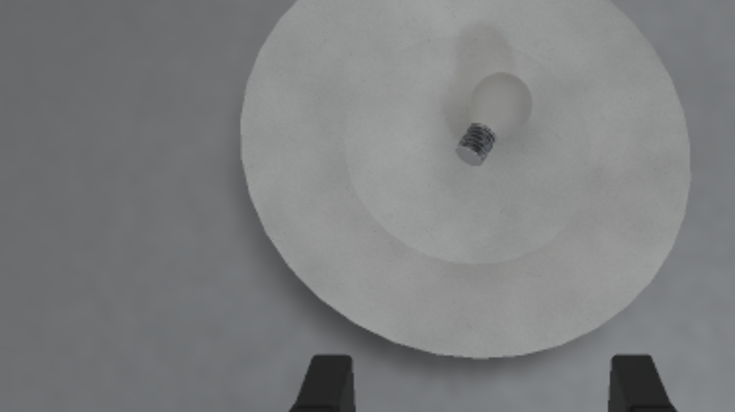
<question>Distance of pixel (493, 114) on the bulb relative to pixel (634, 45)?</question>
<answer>~75 millimeters.</answer>
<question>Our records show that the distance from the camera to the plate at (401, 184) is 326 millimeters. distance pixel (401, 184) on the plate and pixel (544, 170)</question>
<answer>~57 millimeters.</answer>
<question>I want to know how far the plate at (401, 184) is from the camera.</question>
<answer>326 millimeters.</answer>
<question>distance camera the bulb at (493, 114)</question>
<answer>~316 millimeters.</answer>
